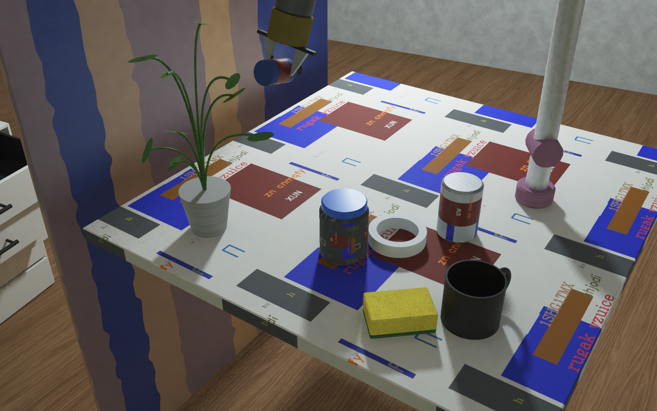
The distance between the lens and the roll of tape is 1162 mm.
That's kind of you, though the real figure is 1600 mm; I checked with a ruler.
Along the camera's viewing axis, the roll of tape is 1600 mm out.
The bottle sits 1574 mm from the camera.
